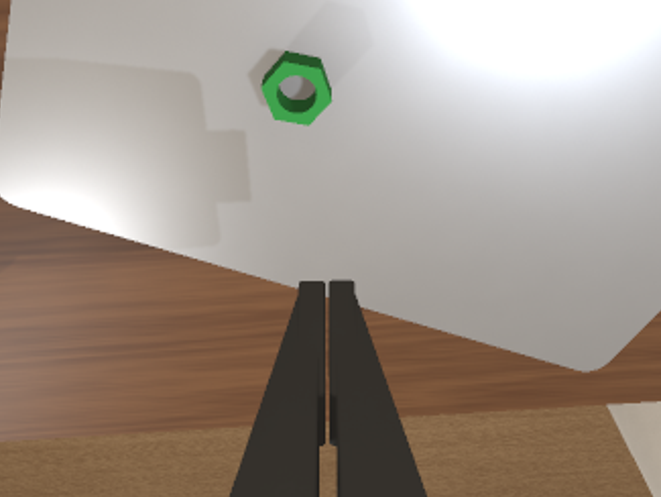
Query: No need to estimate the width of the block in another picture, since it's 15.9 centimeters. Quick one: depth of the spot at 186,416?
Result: 27.9 centimeters
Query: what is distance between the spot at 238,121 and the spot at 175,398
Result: 15 centimeters
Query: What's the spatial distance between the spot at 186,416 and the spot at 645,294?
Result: 21.8 centimeters
